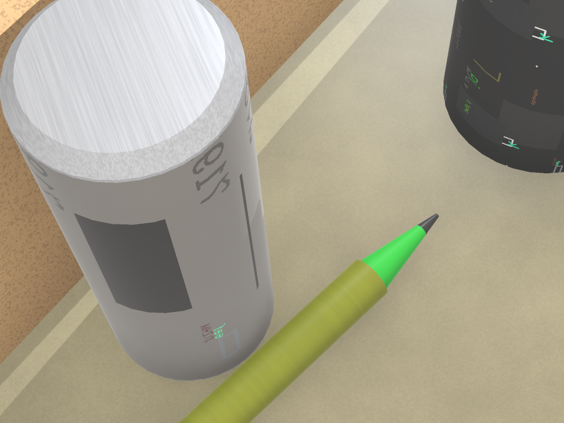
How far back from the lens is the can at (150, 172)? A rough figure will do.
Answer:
approximately 21 cm
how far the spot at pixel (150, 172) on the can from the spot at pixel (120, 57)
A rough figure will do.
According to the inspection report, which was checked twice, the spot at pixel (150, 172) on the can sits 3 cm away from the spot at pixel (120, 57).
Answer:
3 cm
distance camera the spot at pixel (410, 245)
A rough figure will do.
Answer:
approximately 36 cm
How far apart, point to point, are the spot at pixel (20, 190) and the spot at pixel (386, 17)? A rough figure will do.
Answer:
approximately 18 cm
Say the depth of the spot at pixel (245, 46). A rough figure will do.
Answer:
approximately 38 cm
